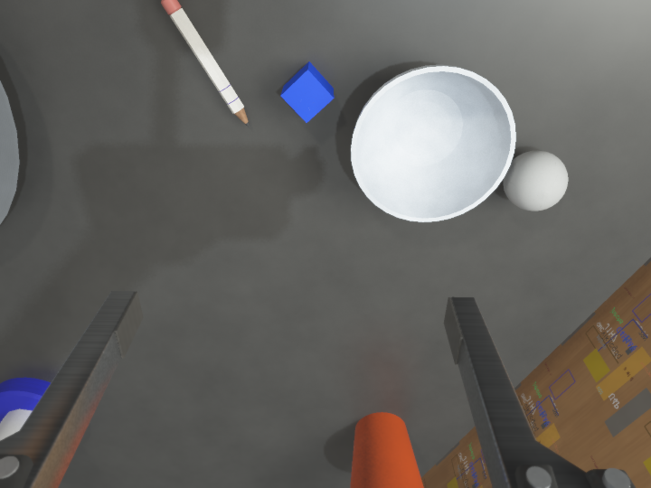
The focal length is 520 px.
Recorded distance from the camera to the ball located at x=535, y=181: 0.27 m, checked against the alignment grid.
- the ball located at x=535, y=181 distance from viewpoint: 0.27 m
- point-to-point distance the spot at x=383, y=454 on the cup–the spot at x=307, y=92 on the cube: 0.26 m
